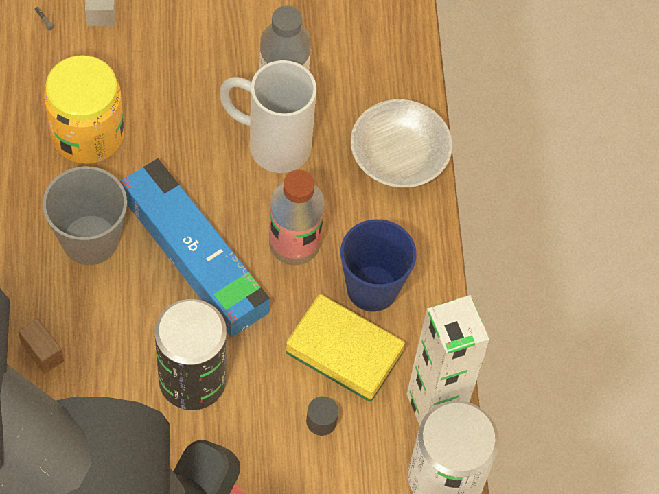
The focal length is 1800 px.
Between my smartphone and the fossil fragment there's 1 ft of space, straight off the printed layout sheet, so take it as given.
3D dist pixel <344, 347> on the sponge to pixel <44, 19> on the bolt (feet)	1.7
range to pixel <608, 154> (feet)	9.1
